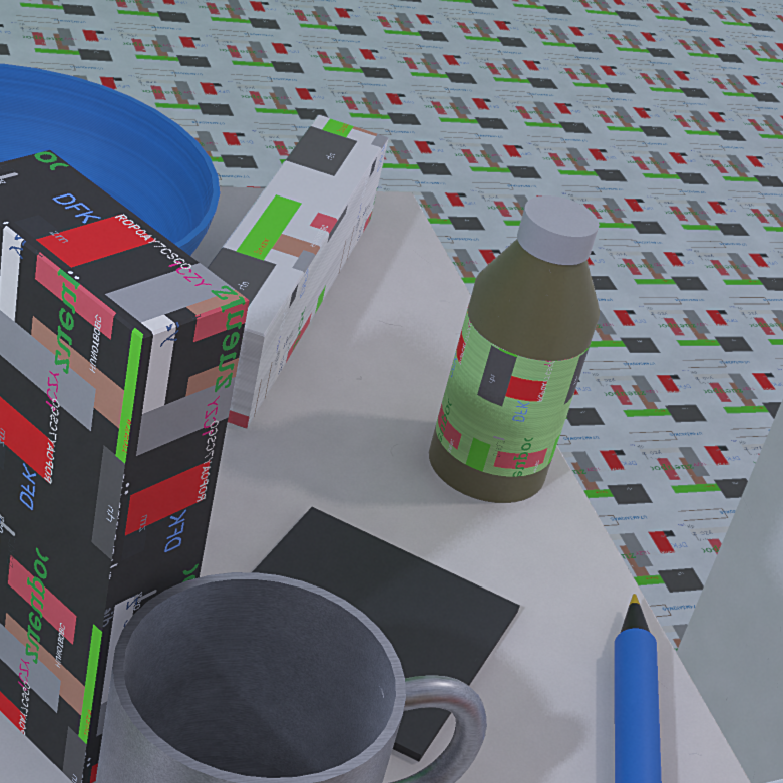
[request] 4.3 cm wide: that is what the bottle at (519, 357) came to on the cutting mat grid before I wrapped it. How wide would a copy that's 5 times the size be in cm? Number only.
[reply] 21.5
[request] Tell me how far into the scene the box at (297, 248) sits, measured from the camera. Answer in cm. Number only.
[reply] 62.9
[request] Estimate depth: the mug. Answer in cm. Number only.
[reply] 47.1
